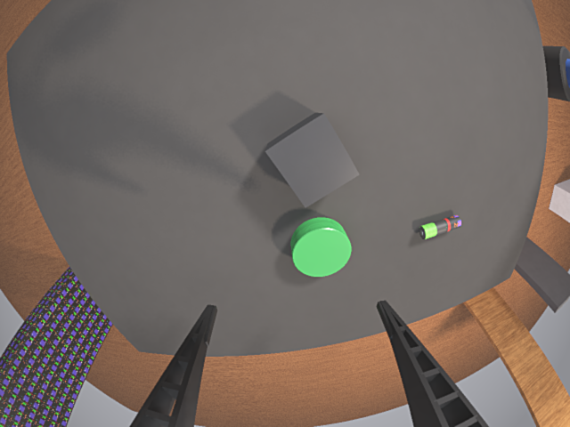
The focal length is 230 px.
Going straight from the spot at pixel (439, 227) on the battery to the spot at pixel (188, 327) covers 33.3 cm.
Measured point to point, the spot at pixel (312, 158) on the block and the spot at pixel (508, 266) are 41.3 cm apart.
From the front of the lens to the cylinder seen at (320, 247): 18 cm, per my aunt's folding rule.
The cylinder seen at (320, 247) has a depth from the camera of 18 cm.
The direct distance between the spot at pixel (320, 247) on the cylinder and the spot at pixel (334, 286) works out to 7.1 cm.
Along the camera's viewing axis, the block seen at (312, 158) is 13.7 cm out.
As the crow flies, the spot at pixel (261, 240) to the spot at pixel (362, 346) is 154.1 cm.
